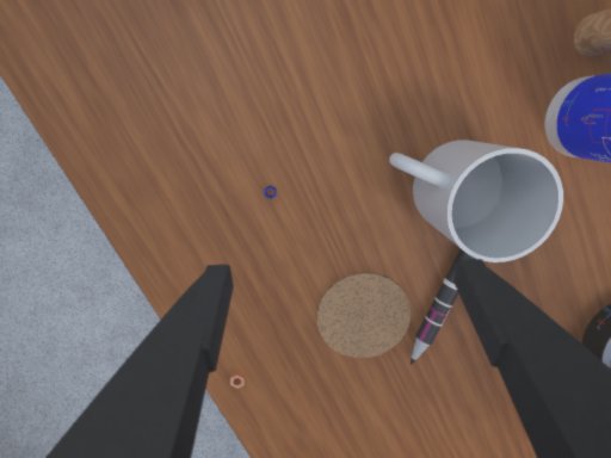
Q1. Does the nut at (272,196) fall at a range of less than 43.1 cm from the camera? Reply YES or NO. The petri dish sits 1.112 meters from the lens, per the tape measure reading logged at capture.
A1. YES

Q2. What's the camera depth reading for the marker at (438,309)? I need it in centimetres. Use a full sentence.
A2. Relative to the camera, the marker at (438,309) sits at a depth of 35.4 cm.

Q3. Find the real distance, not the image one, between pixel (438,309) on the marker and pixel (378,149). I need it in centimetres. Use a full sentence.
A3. The distance from pixel (438,309) on the marker to pixel (378,149) is 15.1 cm.

